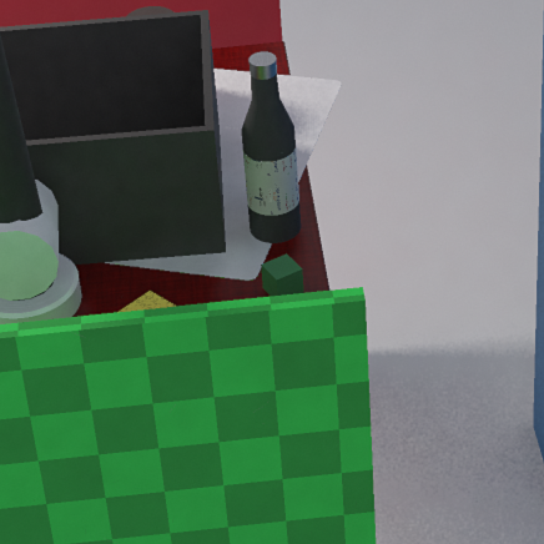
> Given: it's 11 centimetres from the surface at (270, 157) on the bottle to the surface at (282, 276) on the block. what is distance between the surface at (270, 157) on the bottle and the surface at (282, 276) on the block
11 centimetres
